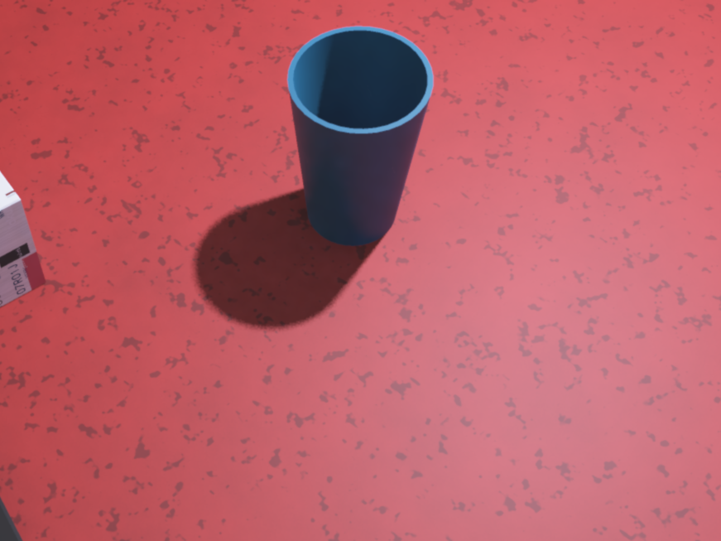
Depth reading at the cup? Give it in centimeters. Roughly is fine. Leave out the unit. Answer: 69
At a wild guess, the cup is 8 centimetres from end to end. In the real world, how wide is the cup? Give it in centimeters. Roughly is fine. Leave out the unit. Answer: 7
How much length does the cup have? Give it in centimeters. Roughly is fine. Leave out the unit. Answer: 12
